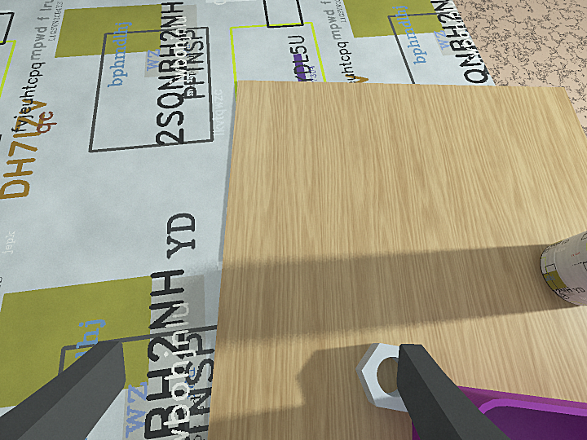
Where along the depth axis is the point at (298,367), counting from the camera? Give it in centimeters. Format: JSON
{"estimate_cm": 22.4}
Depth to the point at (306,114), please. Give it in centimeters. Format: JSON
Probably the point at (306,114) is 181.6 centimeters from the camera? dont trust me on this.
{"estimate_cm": 31.2}
